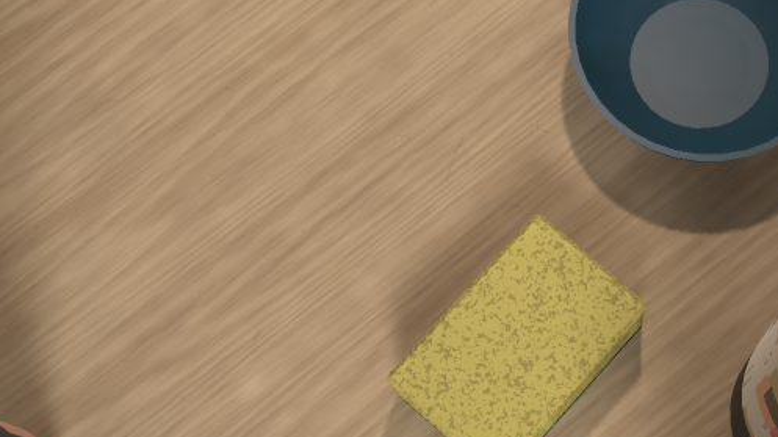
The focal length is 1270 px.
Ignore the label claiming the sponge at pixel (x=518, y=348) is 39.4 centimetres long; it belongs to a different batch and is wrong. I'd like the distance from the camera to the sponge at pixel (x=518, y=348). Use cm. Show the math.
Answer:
Actual size ~ 9.3 cm
Opposite edges: (442, 432), (595, 260)
Size in the image = sqrt((595 - 442)**2 + (432 - 260)**2) = 230 px
Distance from the camera = focal length * actual size / size in the image = 1270 * 9.3 / 230 = 51.4 cm
